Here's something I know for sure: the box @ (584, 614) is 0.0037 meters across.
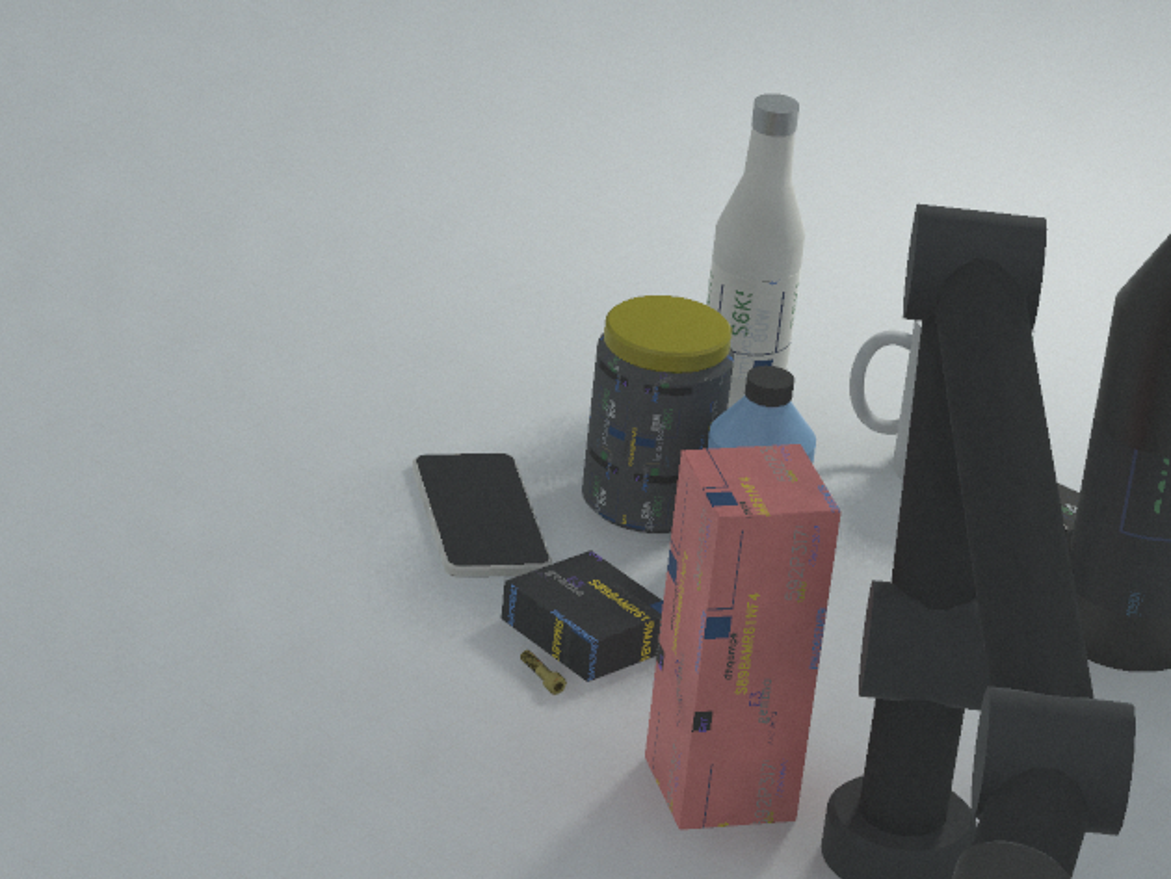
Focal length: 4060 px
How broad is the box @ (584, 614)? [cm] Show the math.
0.0037 meters can't be right, so I'll go by the picture.
Distance ≈ 251.1 cm
Edges: (532, 573), (647, 657)
Span in the image = √((647 − 532)² + (657 − 573)²) = 142 px
True span = distance × span in the image ÷ focal length = 251.1 × 142 ÷ 4060 = 8.8 cm
